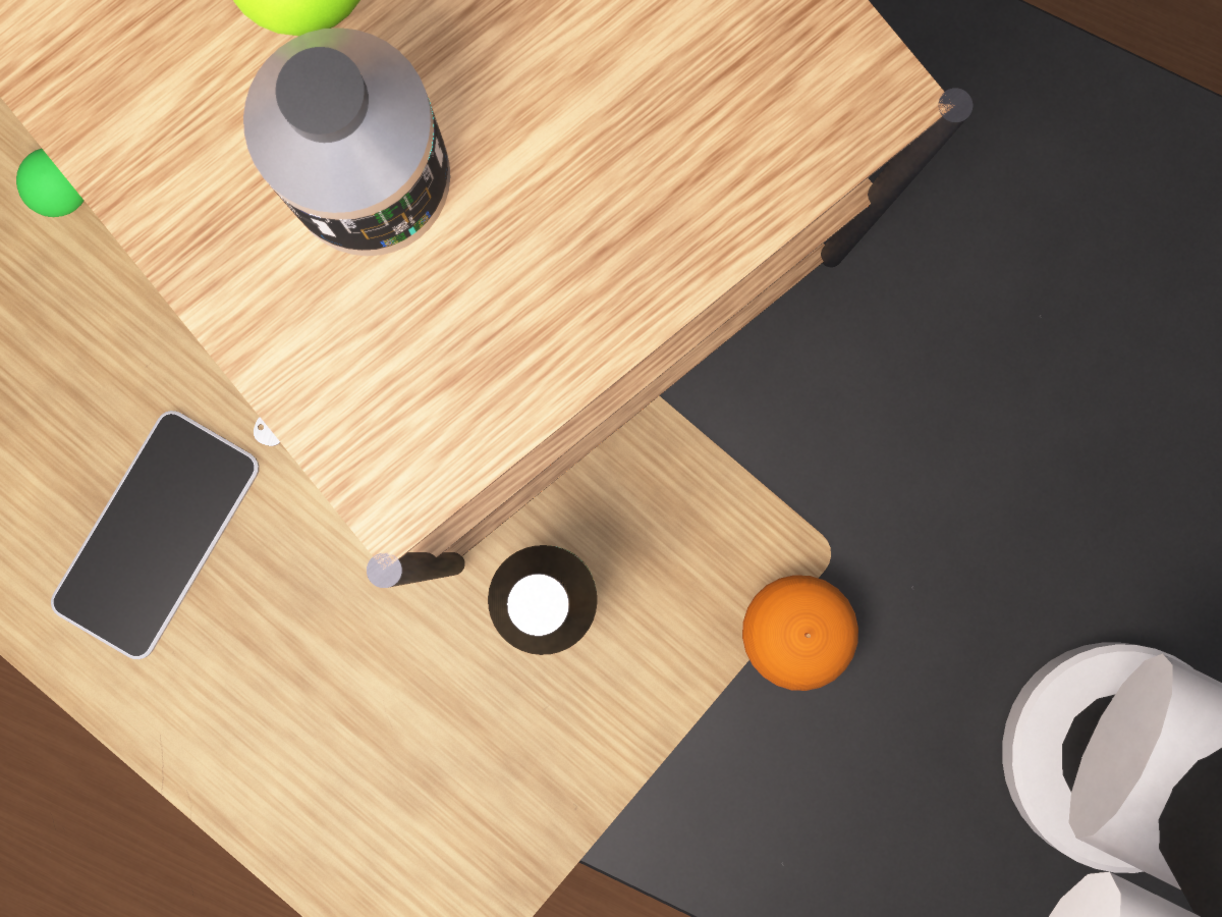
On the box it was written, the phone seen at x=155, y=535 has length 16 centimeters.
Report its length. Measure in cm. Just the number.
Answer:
16
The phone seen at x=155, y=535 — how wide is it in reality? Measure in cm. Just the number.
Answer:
8
